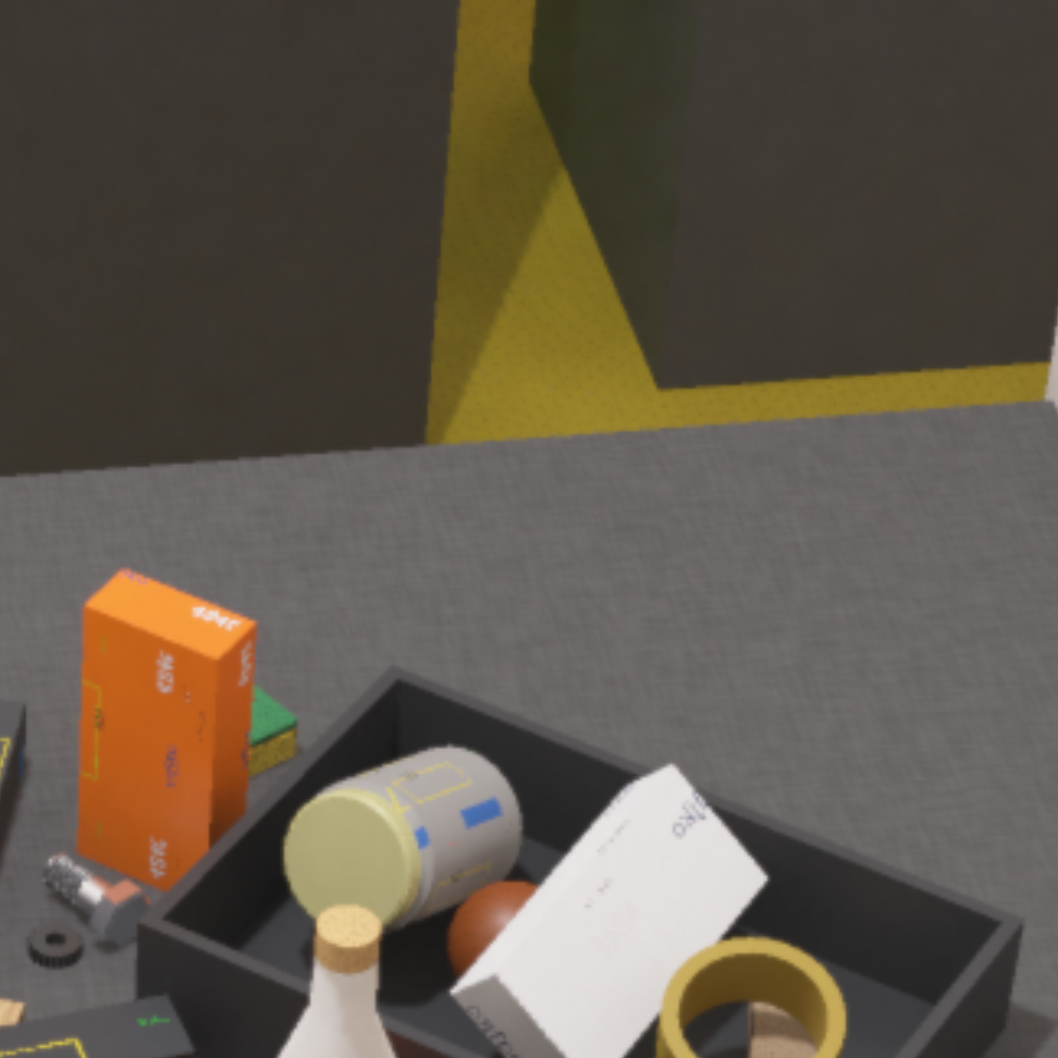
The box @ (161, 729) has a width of 0.3ft.
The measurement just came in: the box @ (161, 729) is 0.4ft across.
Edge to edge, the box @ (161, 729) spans 0.4ft.
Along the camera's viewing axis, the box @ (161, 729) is 12.5ft out.
